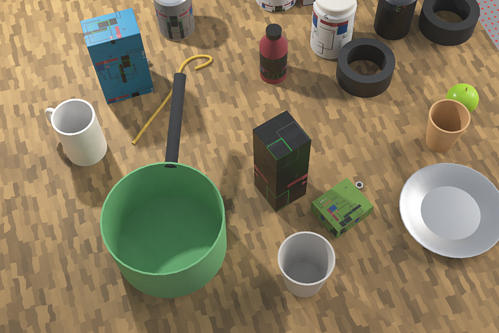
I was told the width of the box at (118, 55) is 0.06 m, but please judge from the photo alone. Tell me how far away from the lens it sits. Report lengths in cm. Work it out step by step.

Physical size ≈ 9.5 cm
Edges: (92, 63), (144, 49)
Size in the image = √((144 - 92)² + (63 - 49)²) = 54 px
Focal length ≈ 690 px
Depth = focal length · physical size / size in the image = 690 · 9.5 / 54 = 121.4 cm
